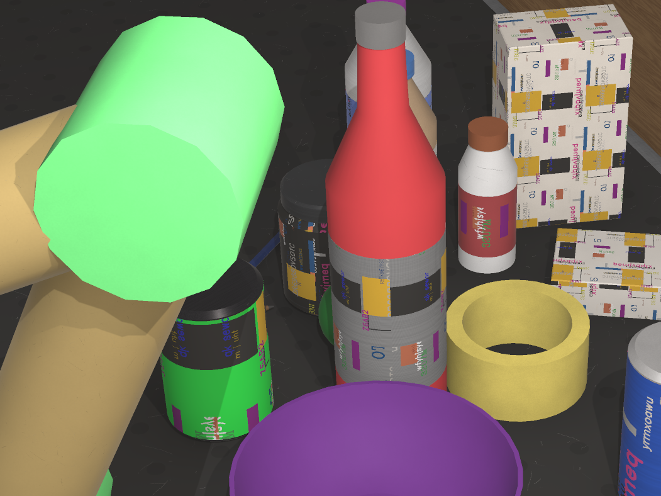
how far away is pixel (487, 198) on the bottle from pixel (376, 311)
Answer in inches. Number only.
8.4
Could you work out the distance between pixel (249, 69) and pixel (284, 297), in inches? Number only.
23.1
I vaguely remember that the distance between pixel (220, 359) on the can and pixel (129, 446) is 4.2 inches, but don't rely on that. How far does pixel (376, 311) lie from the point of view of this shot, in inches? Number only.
41
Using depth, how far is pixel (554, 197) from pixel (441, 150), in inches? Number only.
6
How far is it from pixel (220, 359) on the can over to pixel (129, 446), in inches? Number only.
3.9
